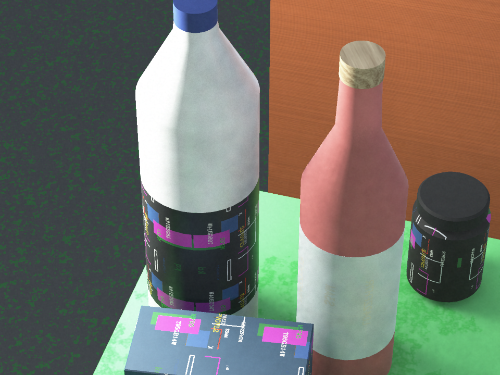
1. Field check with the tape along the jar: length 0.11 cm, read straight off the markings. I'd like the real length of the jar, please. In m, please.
About 0.107 m, going by the photo. Is 0.11 cm a typo?
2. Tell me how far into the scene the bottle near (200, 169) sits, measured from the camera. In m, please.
It's roughly 1.098 m from the lens.
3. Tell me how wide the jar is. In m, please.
The jar: about 0.061 m.
